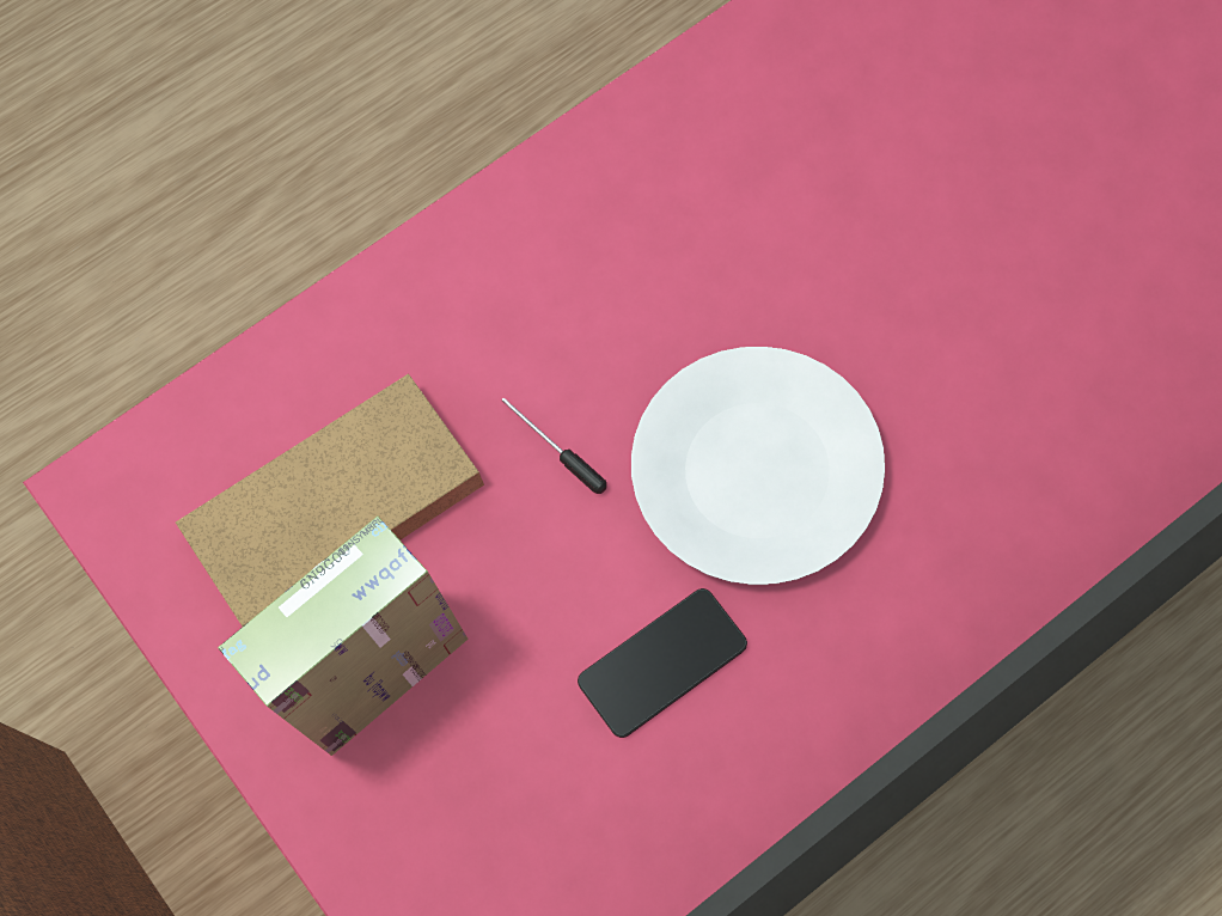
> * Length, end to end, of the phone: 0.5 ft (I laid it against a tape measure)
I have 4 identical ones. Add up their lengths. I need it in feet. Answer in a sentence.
That would be 2 ft.
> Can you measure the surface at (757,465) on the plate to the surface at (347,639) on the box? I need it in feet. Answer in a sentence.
Between the surface at (757,465) on the plate and the surface at (347,639) on the box, the distance is 1.5 ft.
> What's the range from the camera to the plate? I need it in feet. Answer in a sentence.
The z-distance from the camera to the plate is 5.1 ft.
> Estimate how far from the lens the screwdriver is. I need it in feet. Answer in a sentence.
Seen from the camera, the screwdriver lies at a depth of 5.1 ft.
